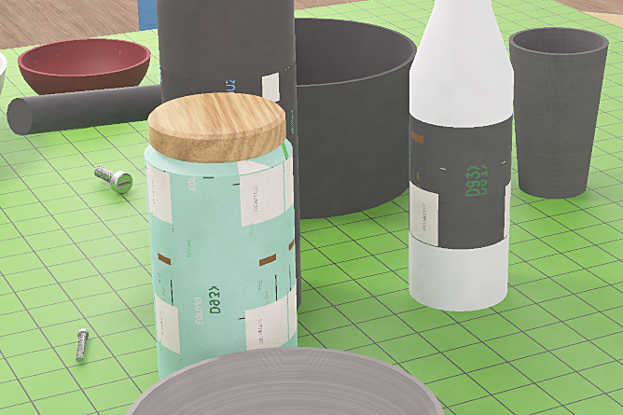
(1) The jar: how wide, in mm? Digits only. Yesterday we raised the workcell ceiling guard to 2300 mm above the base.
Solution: 73
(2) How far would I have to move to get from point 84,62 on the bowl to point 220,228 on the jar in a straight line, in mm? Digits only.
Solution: 592
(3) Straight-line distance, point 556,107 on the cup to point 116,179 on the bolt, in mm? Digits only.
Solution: 310
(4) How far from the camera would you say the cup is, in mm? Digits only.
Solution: 1018
